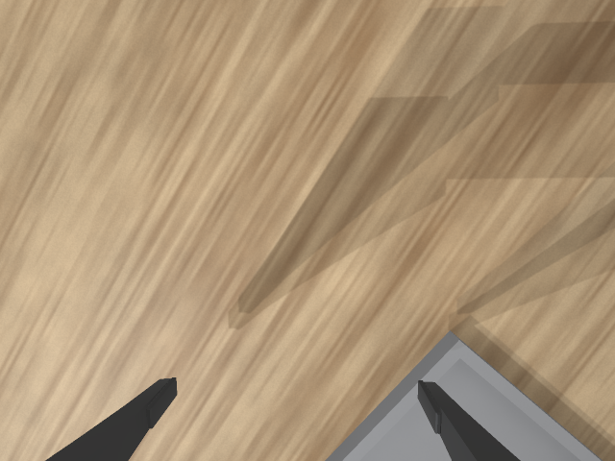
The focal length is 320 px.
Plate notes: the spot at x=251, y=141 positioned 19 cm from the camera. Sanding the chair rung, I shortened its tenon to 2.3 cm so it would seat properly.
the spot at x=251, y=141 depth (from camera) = 19 cm
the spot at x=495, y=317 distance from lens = 19.6 cm
